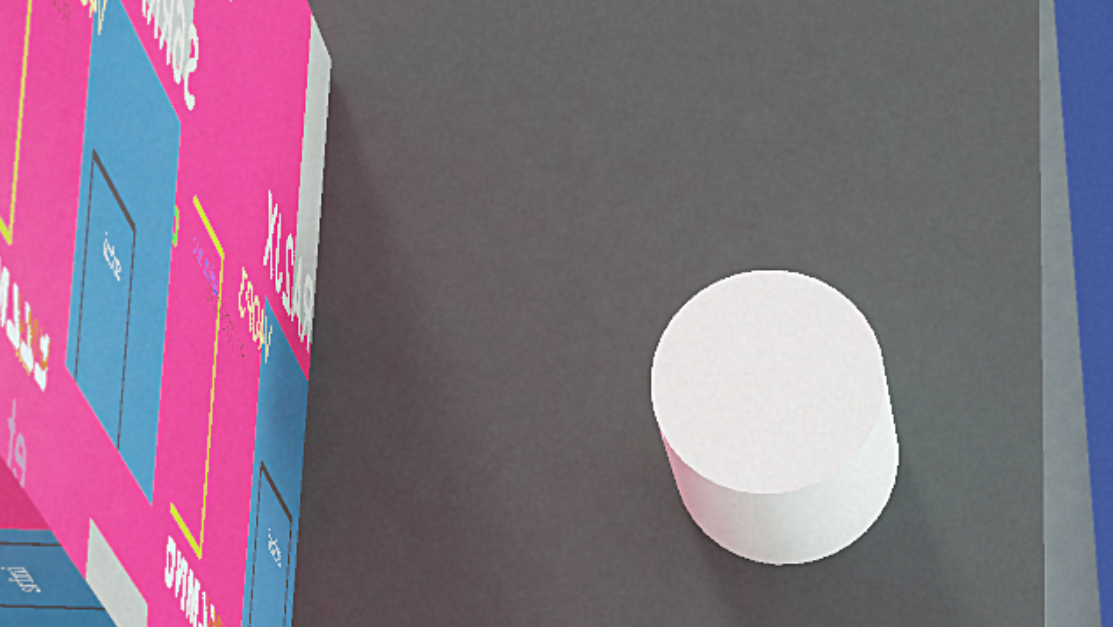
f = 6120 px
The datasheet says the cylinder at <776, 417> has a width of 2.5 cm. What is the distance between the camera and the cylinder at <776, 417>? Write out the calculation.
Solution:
True size ≈ 2.5 cm (from the question)
Endpoints: (663, 439), (887, 395)
Size in pixels = √((887 − 663)² + (439 − 395)²) = 228 px
Depth = focal length × true size / size in pixels = 6120 × 2.5 / 228 = 67.1 cm
